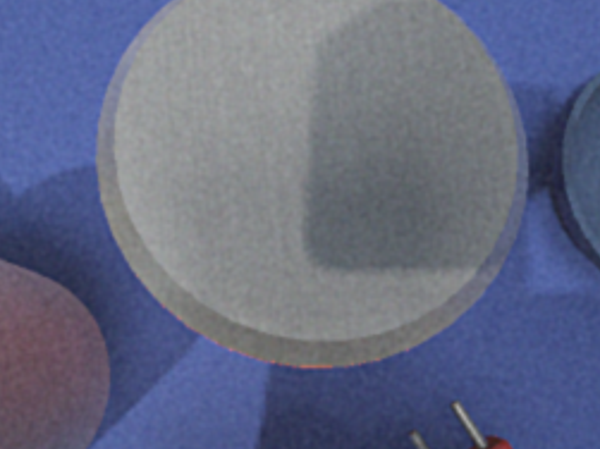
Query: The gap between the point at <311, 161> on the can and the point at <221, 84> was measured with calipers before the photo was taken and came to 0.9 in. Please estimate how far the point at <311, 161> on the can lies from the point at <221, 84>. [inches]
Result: A string stretched from the point at <311, 161> on the can to the point at <221, 84> would measure 0.9 in.
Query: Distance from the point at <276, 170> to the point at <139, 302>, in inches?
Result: The point at <139, 302> and the point at <276, 170> are 5.5 in apart.
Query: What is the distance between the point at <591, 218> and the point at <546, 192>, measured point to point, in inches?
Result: Taking depth into account, the point at <591, 218> and the point at <546, 192> are 0.9 in apart.
